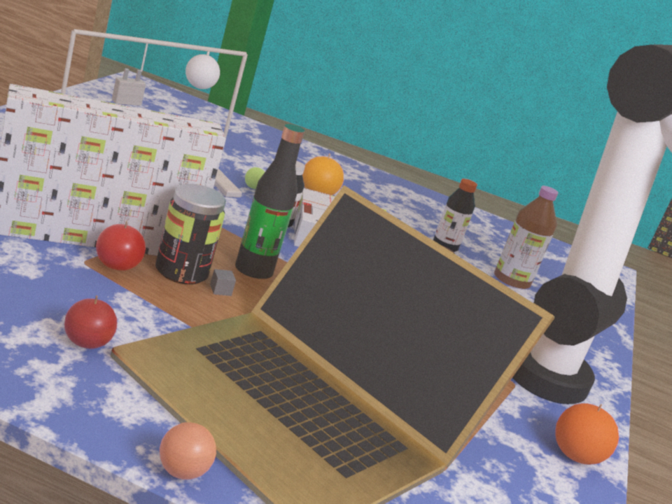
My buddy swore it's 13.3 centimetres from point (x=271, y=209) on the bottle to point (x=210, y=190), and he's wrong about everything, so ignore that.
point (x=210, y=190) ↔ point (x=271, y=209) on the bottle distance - 9.3 centimetres.
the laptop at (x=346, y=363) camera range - 117.7 centimetres.
